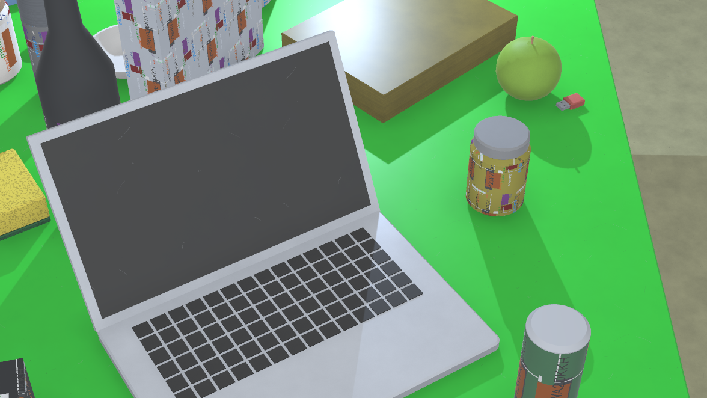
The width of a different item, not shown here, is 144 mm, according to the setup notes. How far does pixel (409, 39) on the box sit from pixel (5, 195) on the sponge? 518 mm
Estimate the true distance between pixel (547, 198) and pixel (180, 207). 406 mm
